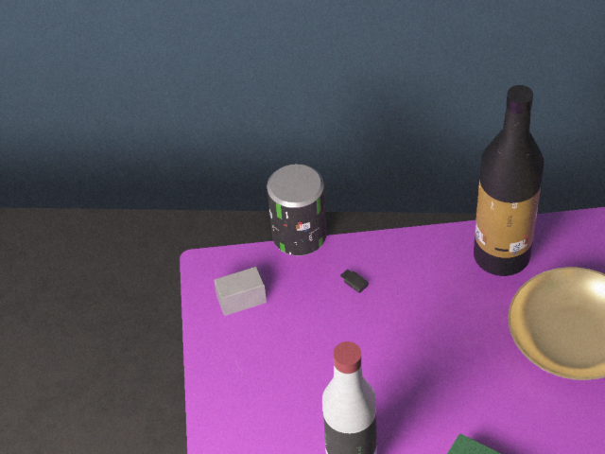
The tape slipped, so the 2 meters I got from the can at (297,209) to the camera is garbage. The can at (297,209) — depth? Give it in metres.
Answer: 1.67 meters
